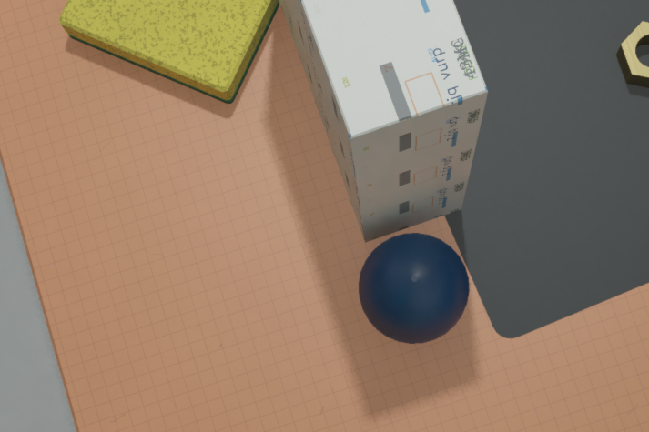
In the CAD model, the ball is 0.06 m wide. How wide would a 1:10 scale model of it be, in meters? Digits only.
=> 0.006
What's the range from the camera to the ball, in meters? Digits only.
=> 0.645
